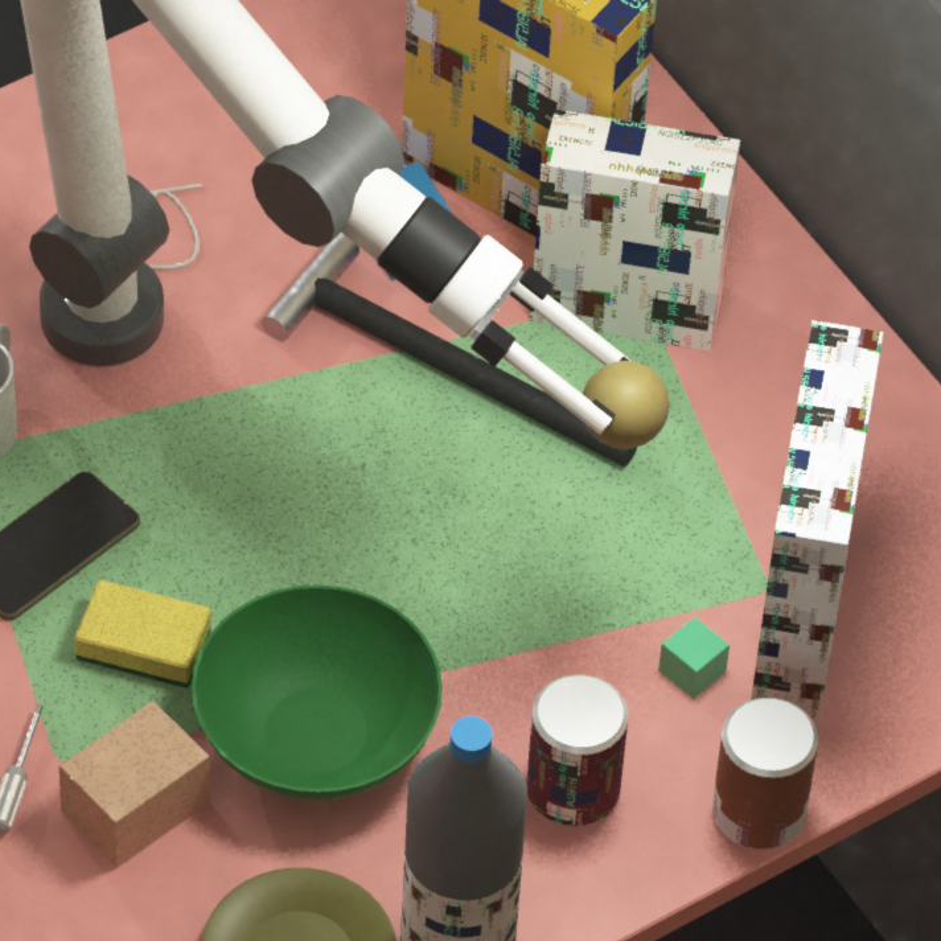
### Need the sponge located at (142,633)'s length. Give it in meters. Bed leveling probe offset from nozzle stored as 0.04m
Roughly 0.1 m.

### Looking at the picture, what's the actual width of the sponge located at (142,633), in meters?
0.07 m, roughly.

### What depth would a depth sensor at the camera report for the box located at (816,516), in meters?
3.86 m or so.

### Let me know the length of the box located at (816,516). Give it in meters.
Approximately 0.3 m.

